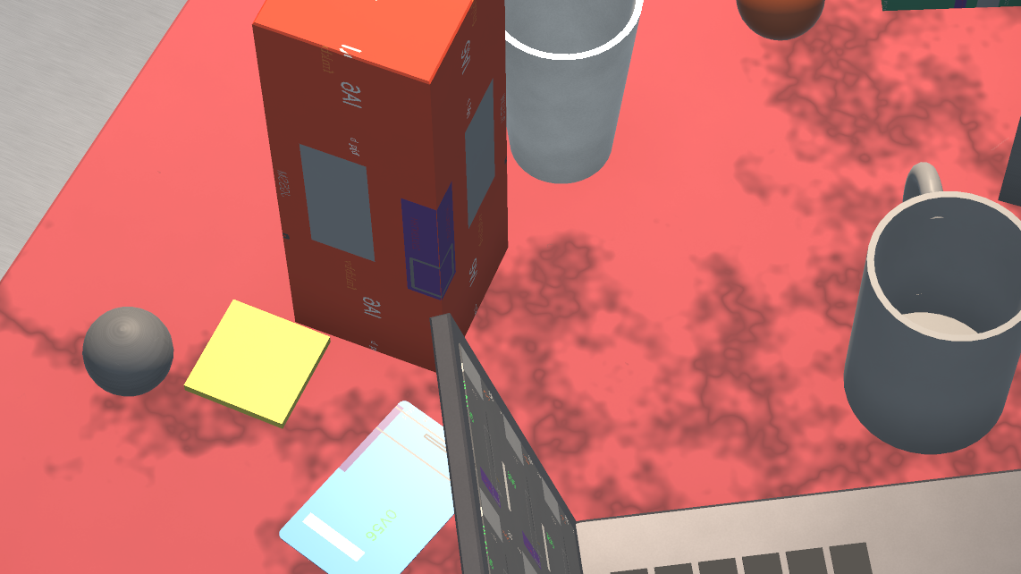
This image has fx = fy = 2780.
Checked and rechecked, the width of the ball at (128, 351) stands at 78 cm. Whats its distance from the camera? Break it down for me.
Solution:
78 cm can't be right, so I'll go by the picture.
Actual size ≈ 3.9 cm
Edges: (96, 383), (159, 320)
Size in the image = sqrt((159 - 96)^2 + (383 - 320)^2) = 89 px
Distance = focal length * actual size / size in the image = 2780 * 3.9 / 89 = 121.8 cm
